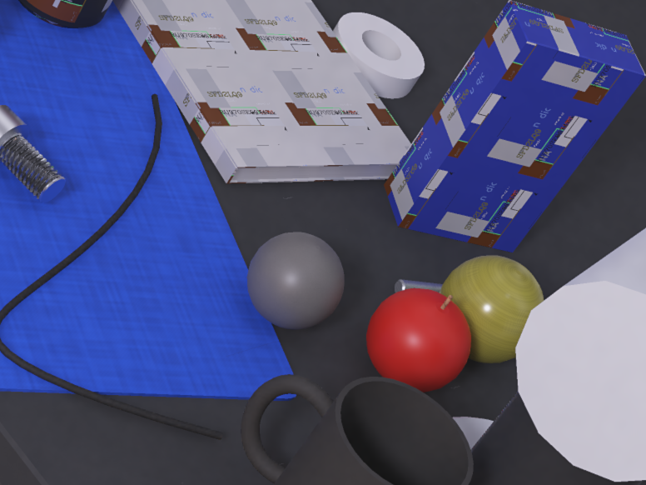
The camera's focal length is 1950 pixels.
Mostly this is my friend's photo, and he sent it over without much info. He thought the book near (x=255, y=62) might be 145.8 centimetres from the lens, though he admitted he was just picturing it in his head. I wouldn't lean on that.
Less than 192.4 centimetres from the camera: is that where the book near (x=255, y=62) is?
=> yes
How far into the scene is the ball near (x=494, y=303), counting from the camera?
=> 116.8 centimetres
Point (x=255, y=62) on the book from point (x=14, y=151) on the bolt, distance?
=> 24.6 centimetres
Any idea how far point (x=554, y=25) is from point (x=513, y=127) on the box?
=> 7 centimetres
